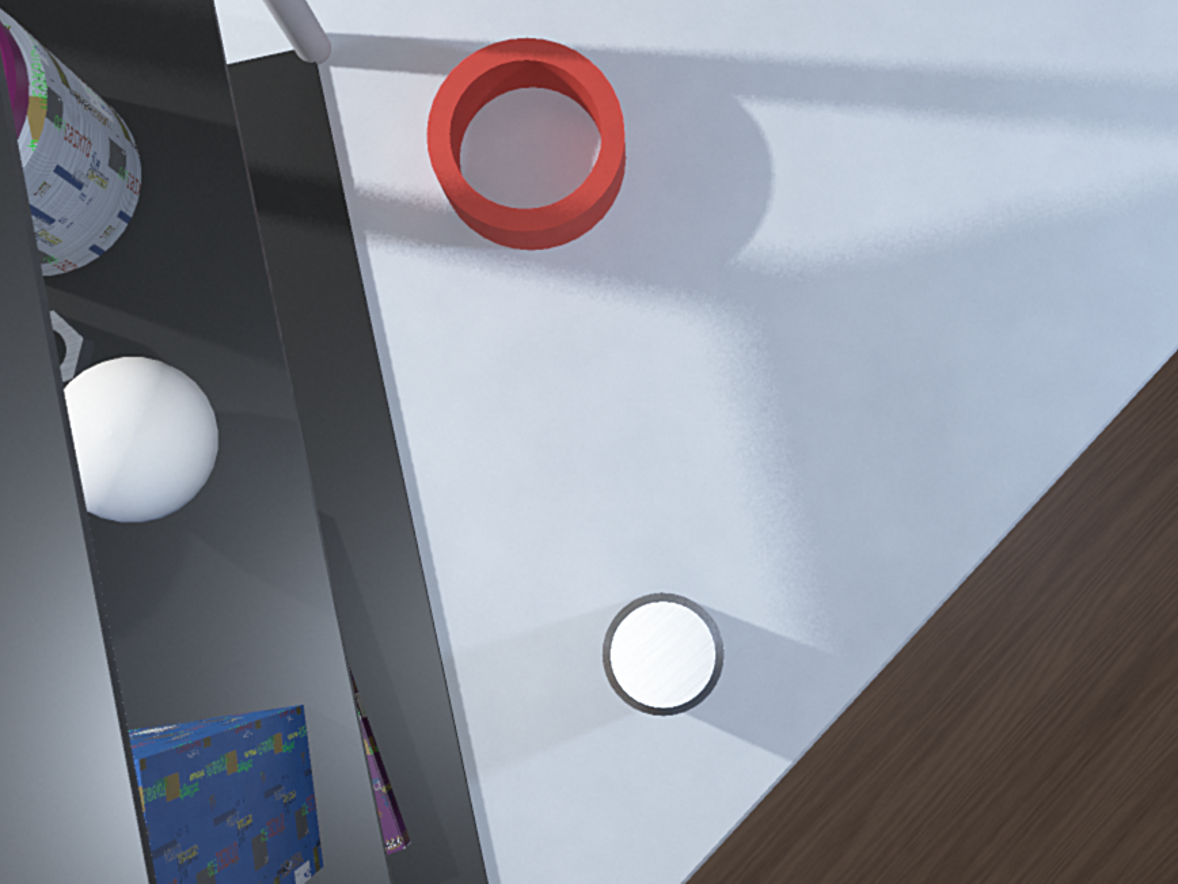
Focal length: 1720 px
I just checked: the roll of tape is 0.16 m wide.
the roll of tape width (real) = 0.16 m
